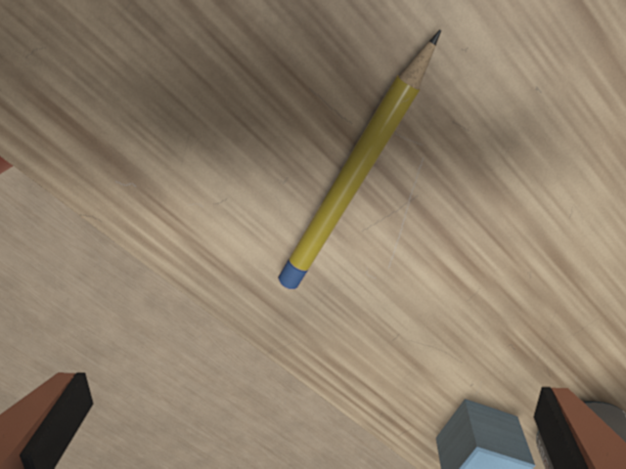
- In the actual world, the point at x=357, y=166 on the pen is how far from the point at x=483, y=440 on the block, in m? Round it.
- About 0.16 meters
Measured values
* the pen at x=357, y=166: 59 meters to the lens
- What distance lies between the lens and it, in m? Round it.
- It looks closer to 0.21 meters, so I'd double-check that 59 meters.
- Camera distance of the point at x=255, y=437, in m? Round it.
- About 1.32 meters
